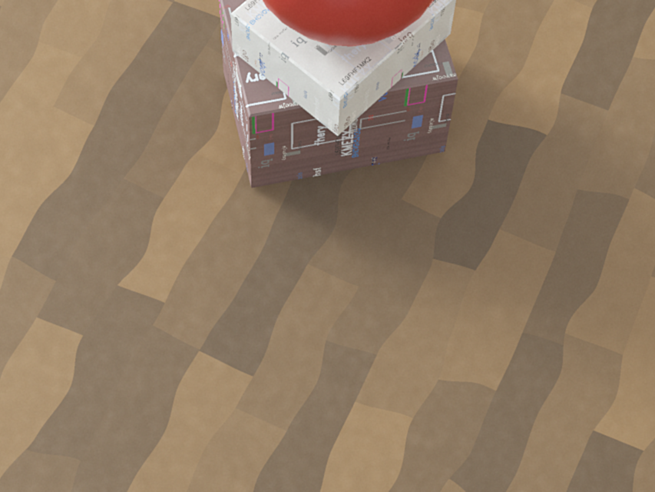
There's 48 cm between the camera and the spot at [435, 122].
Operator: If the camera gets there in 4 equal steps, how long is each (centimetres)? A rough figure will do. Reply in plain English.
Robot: That comes to 12 cm.
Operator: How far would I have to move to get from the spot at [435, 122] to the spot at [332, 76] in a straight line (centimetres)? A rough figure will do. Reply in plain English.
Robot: Straight-line distance, the spot at [435, 122] to the spot at [332, 76]: 6 cm.
